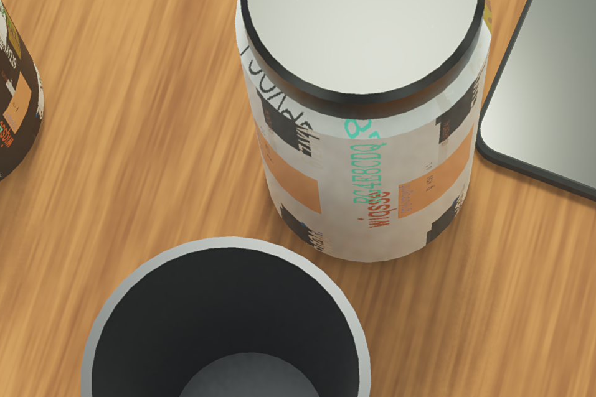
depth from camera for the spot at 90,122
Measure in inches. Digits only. 22.1
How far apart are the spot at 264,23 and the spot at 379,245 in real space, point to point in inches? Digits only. 4.8
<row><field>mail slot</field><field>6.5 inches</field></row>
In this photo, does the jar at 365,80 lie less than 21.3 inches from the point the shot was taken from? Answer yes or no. yes
